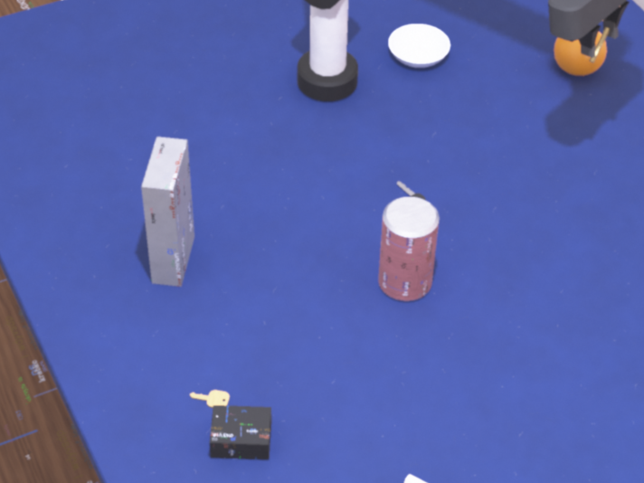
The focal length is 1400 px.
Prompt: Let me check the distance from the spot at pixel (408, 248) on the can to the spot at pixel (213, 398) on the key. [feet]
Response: 0.9 feet

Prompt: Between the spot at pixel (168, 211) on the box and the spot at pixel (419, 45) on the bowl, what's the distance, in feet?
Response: 1.9 feet

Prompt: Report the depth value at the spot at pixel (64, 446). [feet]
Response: 7.8 feet

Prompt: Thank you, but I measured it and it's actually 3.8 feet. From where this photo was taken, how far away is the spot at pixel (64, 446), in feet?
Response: 3.8 feet

